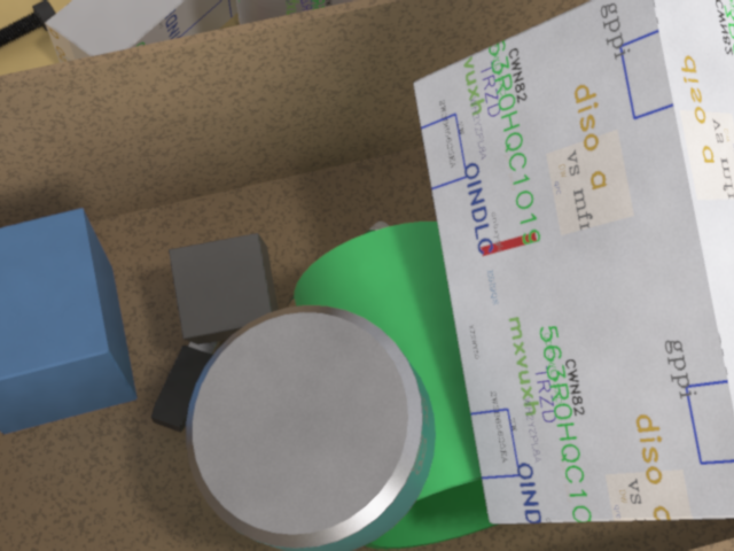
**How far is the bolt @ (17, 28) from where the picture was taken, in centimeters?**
Roughly 61.7 cm

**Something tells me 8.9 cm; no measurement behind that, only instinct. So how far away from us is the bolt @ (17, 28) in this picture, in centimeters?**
Roughly 61.7 cm

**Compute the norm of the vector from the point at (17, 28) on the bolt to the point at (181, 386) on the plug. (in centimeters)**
Roughly 23.5 cm

